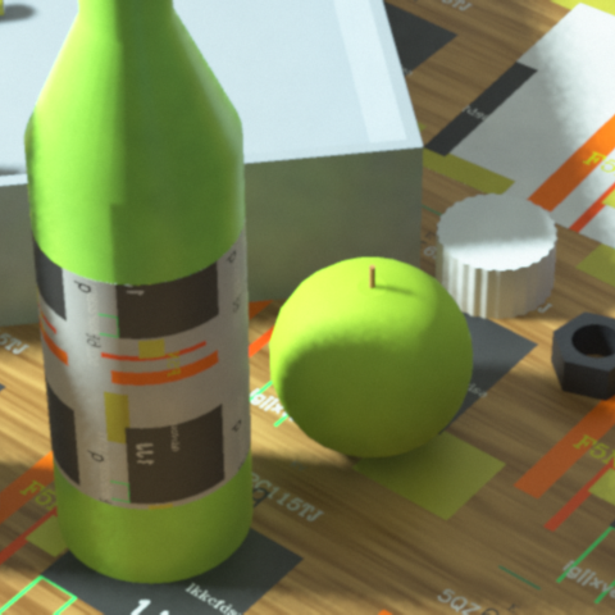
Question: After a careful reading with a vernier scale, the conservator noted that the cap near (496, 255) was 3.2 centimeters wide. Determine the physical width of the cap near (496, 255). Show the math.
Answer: True size: about 3.2 cm, as given
So the width is 3.2 cm.
